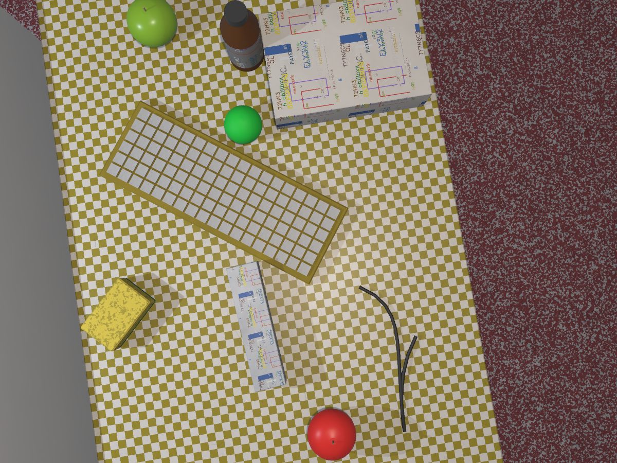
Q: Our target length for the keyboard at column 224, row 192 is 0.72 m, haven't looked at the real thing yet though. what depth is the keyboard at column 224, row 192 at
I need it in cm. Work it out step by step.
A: Physical size ≈ 35.6 cm
Endpoints: (120, 137), (328, 246)
Size in the image = sqrt((328 - 120)^2 + (246 - 137)^2) = 235 px
Focal length ≈ 540 px
Distance from the camera = focal length * physical size / size in the image = 540 * 35.6 / 235 = 81.8 cm
